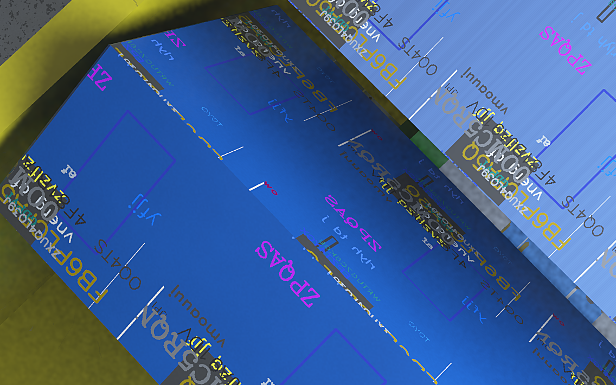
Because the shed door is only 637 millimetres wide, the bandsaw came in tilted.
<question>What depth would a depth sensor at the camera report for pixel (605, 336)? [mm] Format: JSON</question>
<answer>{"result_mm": 461}</answer>
